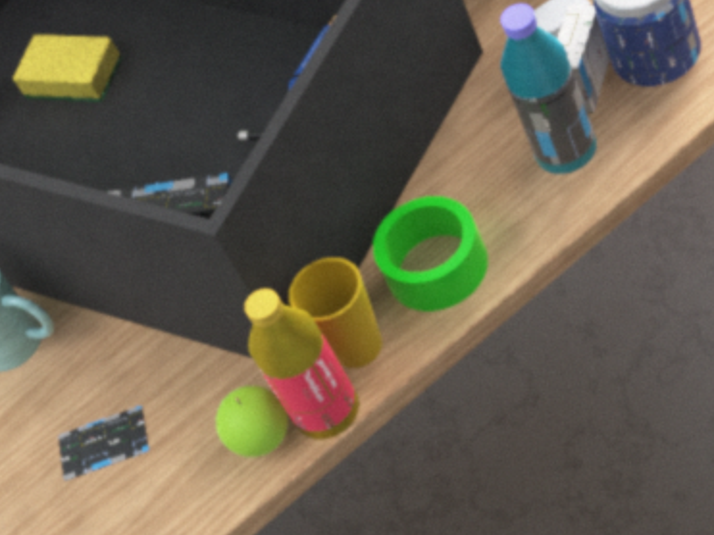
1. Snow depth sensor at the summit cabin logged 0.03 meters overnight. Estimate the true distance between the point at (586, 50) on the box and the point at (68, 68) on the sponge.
approx. 0.58 meters
